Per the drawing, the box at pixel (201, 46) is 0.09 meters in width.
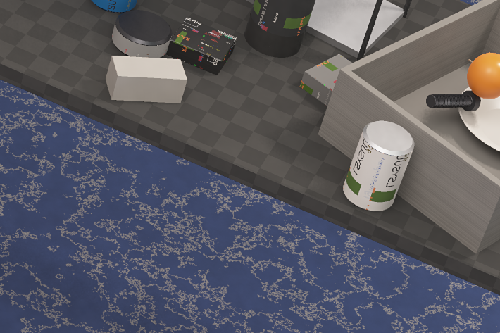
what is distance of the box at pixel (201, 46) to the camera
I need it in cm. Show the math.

Physical size ~ 9.0 cm, as given
Opposite edges: (174, 34), (229, 57)
Apparent size = sqrt((229 - 174)**2 + (57 - 34)**2) = 60 px
Focal length ~ 2180 px
Depth = focal length * physical size / apparent size = 2180 * 9.0 / 60 = 327.0 cm
